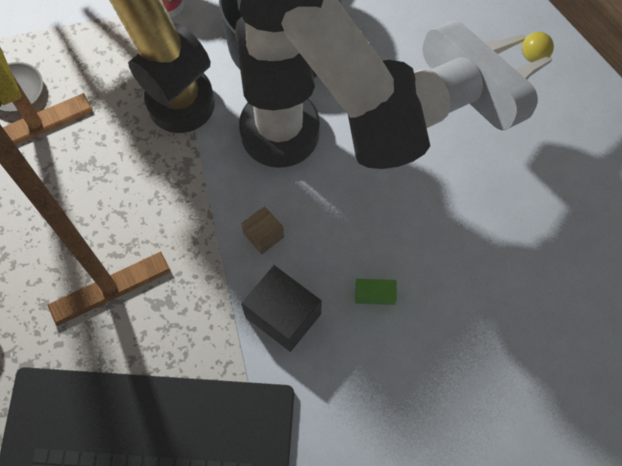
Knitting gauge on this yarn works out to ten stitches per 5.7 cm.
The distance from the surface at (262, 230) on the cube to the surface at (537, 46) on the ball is 41.8 cm.
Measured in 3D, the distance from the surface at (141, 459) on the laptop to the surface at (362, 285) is 34.5 cm.
